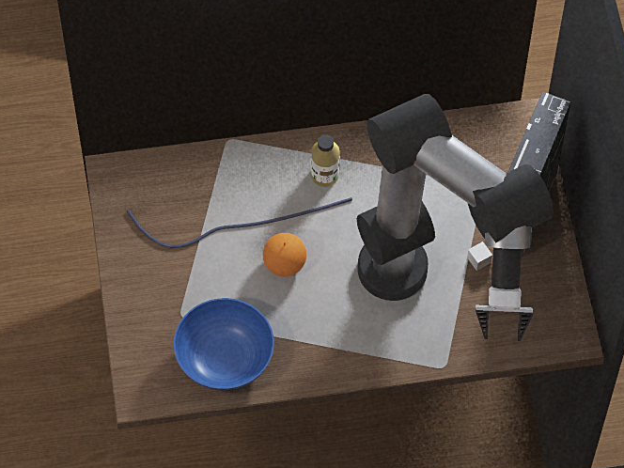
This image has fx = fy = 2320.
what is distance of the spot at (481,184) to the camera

The spot at (481,184) sits about 3.86 m away.

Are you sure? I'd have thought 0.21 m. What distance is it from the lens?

That's 3.86 m.

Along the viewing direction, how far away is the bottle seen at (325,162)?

4.4 m, roughly.

